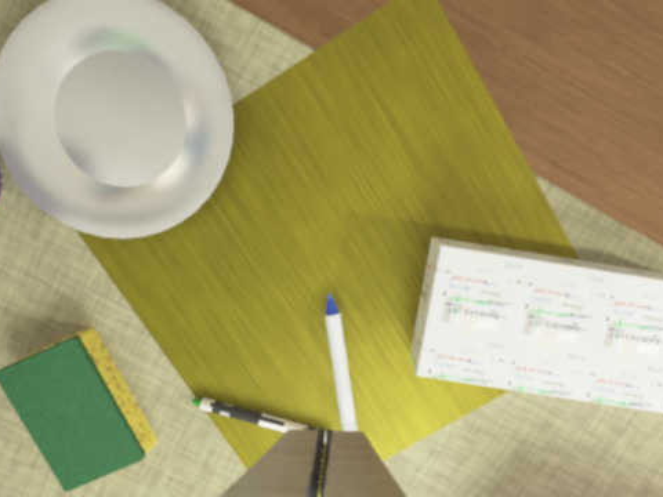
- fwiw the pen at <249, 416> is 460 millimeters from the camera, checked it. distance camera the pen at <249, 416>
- 460 millimeters
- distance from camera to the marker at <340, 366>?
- 441 millimeters
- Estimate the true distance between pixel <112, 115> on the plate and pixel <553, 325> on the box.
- 438 millimeters
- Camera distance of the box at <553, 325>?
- 383 millimeters
